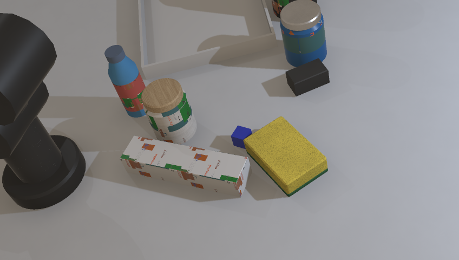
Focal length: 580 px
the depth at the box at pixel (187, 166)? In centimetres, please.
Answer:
The distance from the camera to the box at pixel (187, 166) is 86 cm.
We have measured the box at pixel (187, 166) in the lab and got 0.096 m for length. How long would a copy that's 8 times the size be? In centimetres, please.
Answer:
It works out to 76.8 cm.
